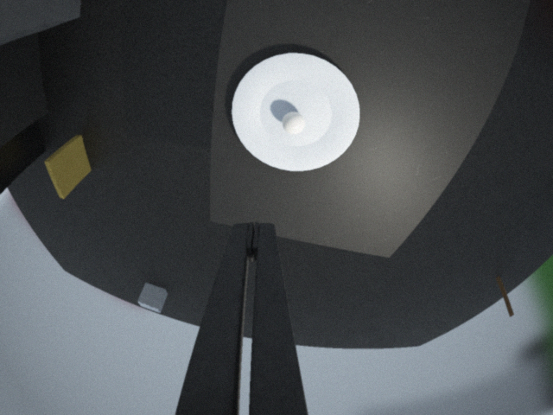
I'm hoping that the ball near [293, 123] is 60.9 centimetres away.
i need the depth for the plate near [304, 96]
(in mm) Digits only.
362
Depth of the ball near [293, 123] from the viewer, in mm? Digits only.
361
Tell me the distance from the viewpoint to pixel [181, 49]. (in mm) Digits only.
887
